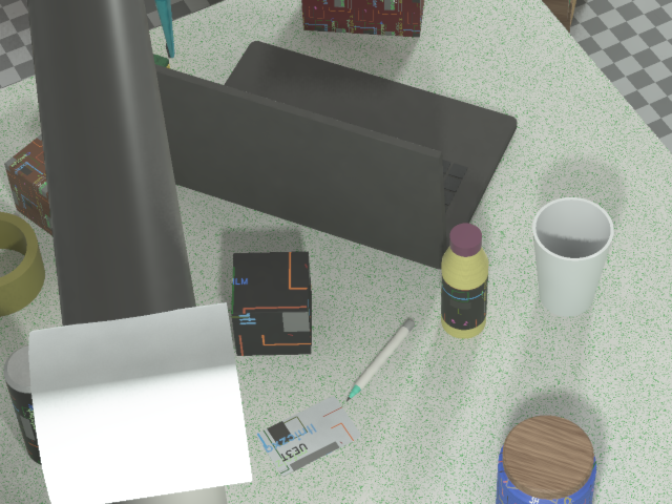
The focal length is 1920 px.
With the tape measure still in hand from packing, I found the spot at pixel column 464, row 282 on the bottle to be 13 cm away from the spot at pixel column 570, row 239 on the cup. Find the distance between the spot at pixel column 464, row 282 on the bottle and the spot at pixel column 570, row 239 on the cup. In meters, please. 0.13 metres
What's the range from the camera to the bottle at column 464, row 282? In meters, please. about 1.68 metres
